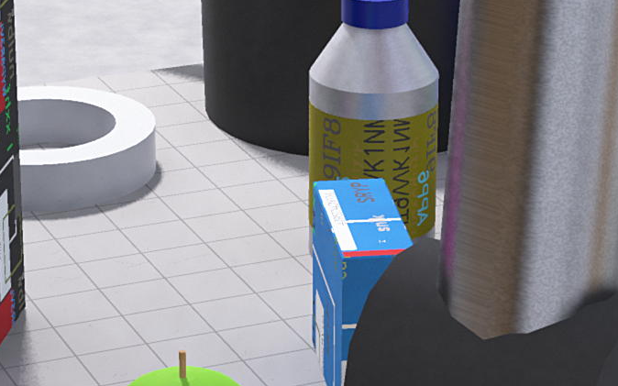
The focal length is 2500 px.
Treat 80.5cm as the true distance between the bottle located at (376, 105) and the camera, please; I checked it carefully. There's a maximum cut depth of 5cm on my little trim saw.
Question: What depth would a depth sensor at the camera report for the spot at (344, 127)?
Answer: 81cm

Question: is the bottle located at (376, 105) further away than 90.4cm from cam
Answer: no

